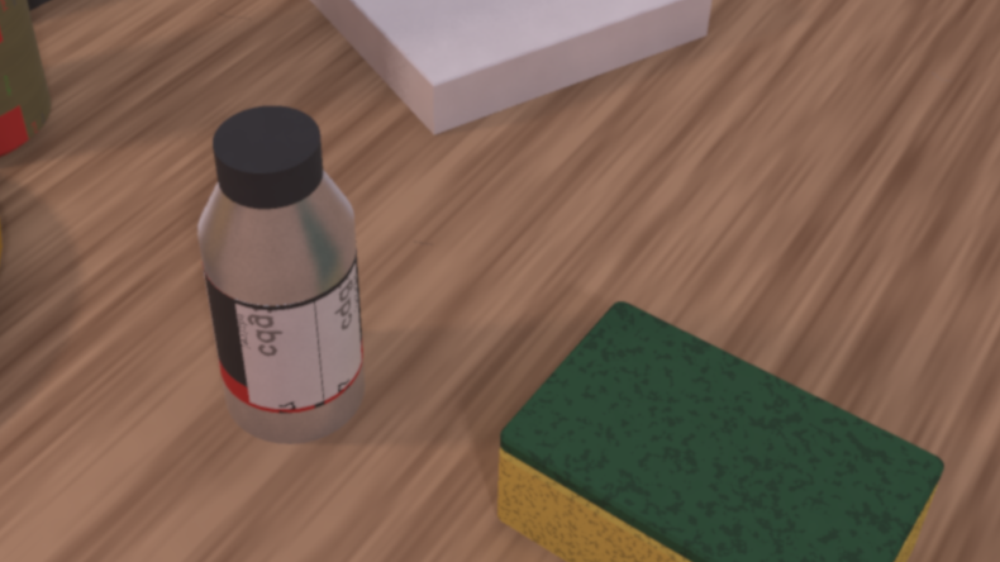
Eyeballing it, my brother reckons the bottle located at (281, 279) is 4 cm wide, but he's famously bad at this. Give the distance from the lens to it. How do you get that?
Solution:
Actual span ≈ 4.4 cm
Endpoints: (205, 280), (357, 268)
Span in pixels = √((357 − 205)² + (280 − 268)²) = 152 px
Focal length ≈ 1310 px
Depth = focal length × actual span ÷ span in pixels = 1310 × 4.4 ÷ 152 = 37.9 cm
